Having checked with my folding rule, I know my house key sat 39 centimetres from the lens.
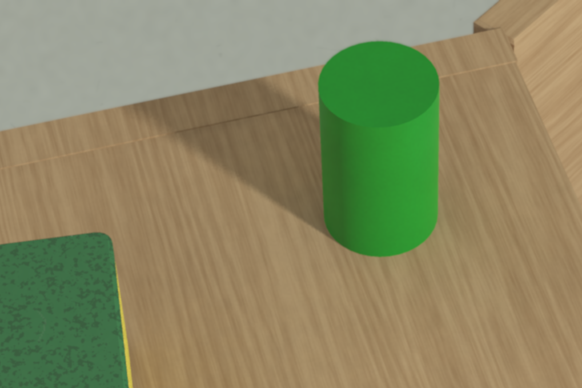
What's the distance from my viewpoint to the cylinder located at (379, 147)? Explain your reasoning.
Actual size ~ 2.8 cm
Edge pixels: (321, 148), (438, 148)
Apparent size = 438 - 321 = 117 px
Focal length ~ 2300 px
Depth = focal length * actual size / apparent size = 2300 * 2.8 / 117 = 55.0 cm
